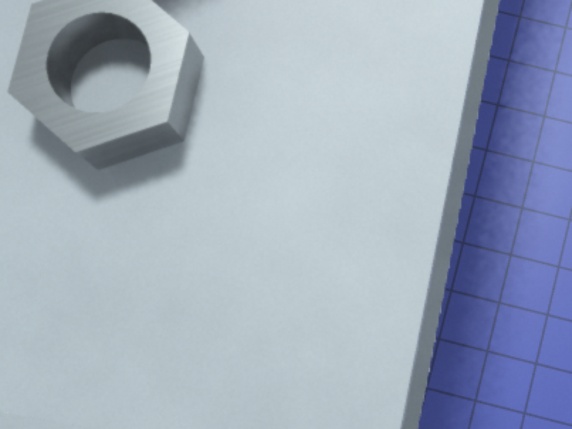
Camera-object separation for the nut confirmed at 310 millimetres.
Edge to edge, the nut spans 47 millimetres.
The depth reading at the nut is 310 millimetres.
